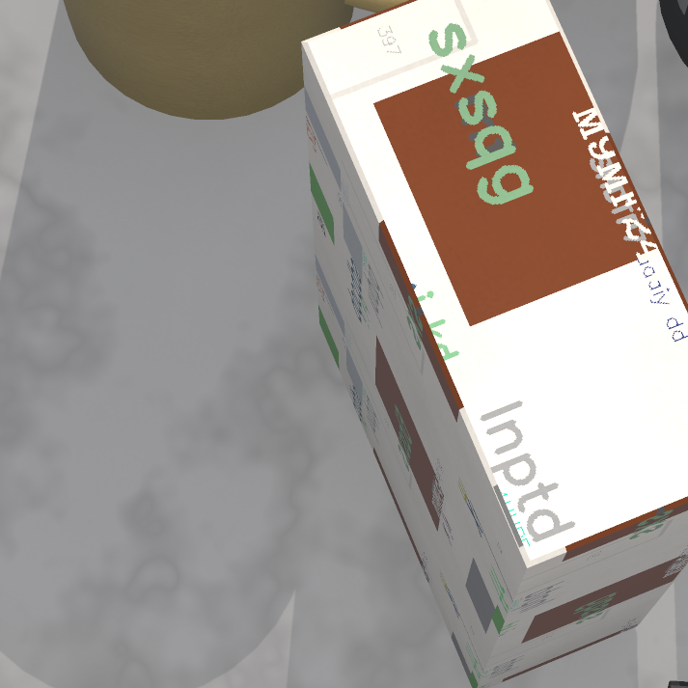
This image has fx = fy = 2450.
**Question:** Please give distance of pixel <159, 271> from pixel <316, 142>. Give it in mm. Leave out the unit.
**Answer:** 146

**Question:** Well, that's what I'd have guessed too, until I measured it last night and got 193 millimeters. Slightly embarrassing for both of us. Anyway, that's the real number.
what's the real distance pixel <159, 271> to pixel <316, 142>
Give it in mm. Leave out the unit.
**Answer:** 193

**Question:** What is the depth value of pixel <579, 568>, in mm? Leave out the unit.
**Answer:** 522

